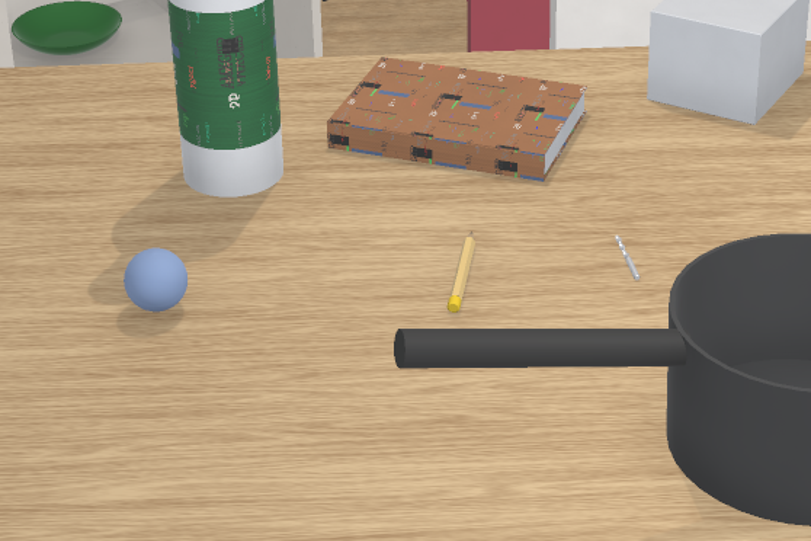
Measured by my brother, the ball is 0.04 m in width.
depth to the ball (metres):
1.25
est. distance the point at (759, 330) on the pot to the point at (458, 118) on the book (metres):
0.35
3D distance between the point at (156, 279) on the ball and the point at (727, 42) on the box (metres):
0.48
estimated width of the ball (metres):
0.04
